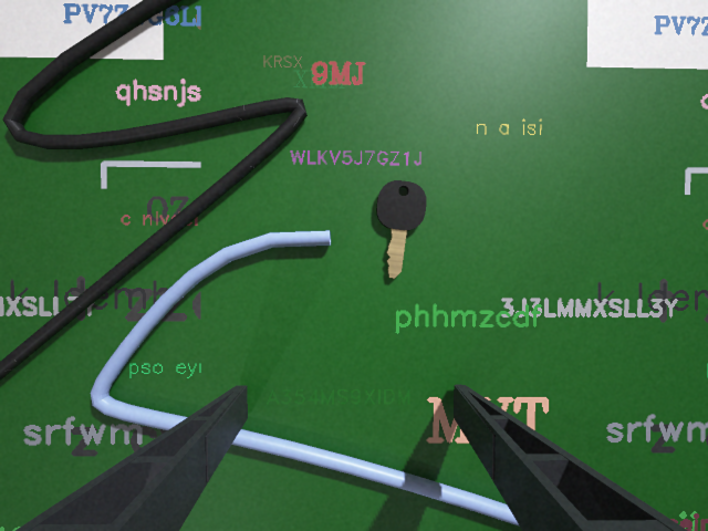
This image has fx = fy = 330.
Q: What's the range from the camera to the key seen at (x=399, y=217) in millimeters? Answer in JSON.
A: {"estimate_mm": 126}
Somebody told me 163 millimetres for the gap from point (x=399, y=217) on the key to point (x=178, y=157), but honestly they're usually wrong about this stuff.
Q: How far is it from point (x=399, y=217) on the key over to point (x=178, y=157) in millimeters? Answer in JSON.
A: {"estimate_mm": 89}
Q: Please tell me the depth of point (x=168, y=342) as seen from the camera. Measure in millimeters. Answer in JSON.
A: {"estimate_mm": 128}
